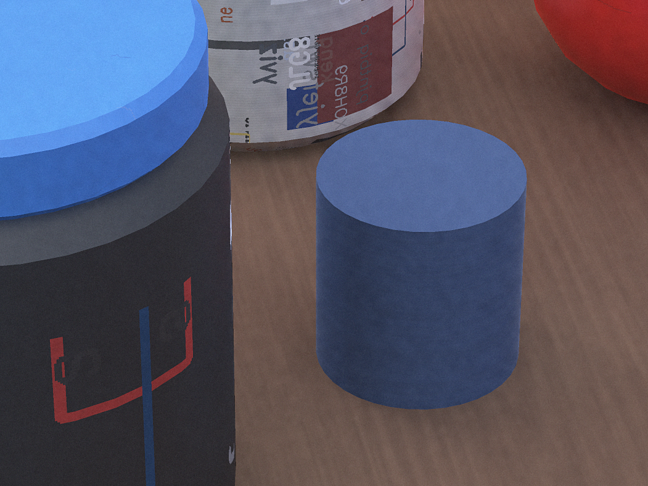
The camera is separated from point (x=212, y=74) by 24.8 inches.
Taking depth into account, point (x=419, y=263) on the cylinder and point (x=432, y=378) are 1.1 inches apart.
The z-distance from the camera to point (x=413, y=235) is 21.5 inches.
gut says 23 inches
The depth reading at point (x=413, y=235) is 21.5 inches.
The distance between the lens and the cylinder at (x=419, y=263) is 21.7 inches.
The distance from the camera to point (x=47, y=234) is 18.5 inches.
